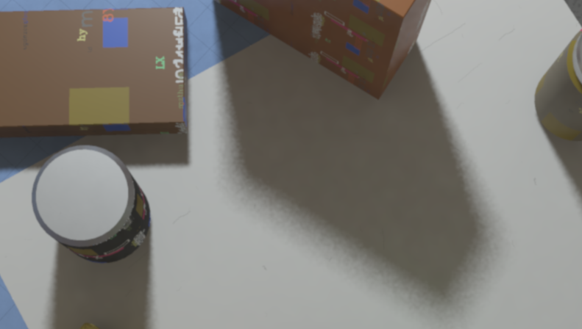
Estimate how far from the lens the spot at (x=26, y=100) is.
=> 91.9 cm
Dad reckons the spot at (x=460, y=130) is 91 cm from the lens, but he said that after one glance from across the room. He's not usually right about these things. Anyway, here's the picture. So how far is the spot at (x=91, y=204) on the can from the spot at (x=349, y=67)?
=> 23.6 cm
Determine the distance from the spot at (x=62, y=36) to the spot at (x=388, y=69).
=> 26.3 cm
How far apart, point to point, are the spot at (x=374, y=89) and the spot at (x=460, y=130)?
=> 8 cm
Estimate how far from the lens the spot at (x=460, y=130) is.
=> 95.4 cm
